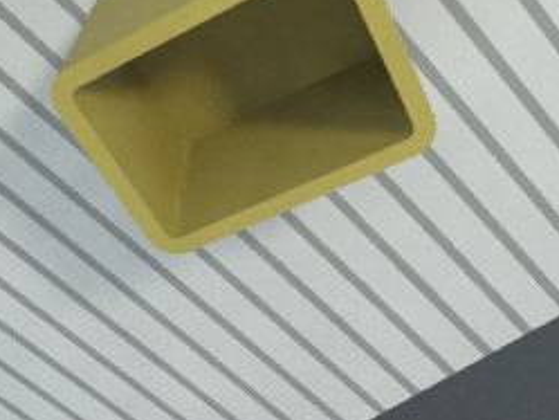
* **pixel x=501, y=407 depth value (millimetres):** 1653
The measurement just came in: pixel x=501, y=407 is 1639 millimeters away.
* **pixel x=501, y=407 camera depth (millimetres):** 1639
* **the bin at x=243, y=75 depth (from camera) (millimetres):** 287
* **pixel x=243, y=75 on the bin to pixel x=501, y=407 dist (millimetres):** 1497
